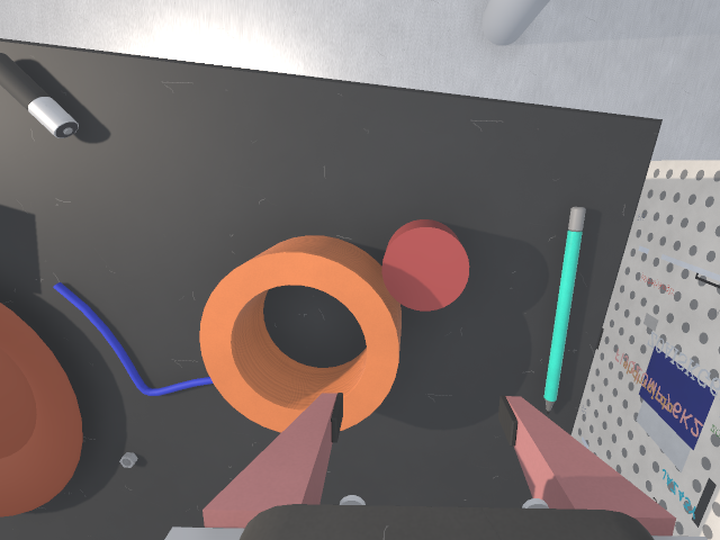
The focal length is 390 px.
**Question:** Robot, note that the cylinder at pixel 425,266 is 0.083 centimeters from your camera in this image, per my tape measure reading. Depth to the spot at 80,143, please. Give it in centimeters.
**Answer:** 25.4 centimeters

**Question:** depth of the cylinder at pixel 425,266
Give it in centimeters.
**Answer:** I think there's been a mix-up: it looks like 21.4 centimeters, not 0.083 centimeters.

